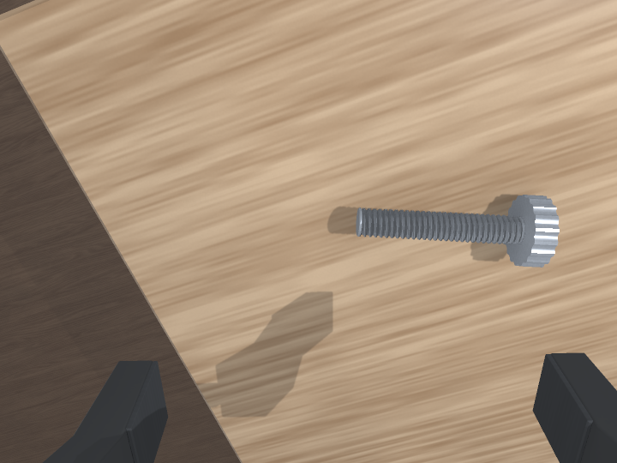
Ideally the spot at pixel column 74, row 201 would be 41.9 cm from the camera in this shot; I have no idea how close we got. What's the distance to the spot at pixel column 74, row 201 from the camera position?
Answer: Approx. 110.6 cm
